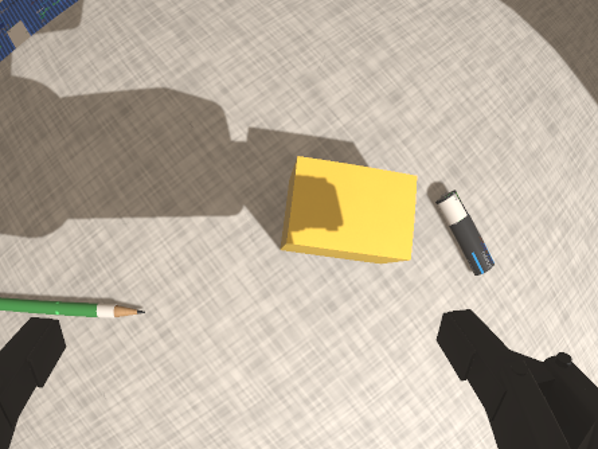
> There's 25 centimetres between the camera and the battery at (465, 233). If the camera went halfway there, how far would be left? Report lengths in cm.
12.5 centimetres
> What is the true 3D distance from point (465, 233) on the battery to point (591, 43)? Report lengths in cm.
27.5 centimetres
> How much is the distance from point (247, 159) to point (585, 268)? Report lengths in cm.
28 centimetres
